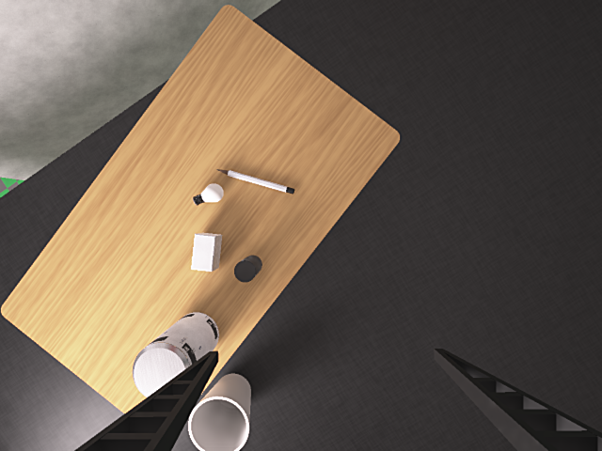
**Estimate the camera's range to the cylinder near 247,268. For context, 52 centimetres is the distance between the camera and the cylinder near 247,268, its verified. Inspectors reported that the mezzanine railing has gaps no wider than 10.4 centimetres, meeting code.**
52 centimetres.

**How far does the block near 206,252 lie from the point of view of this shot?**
About 55.3 centimetres.

